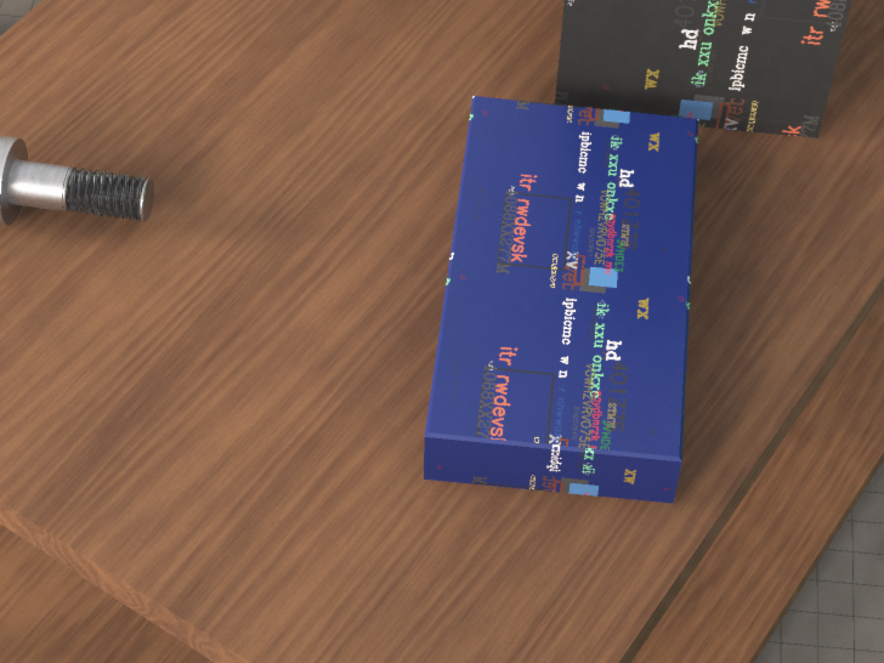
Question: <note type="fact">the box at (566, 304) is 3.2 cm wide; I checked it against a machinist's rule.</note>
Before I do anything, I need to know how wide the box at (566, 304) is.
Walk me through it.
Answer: True size ≈ 3.2 cm (your figure)
There's nothing to calculate: the width is 3.2 cm.
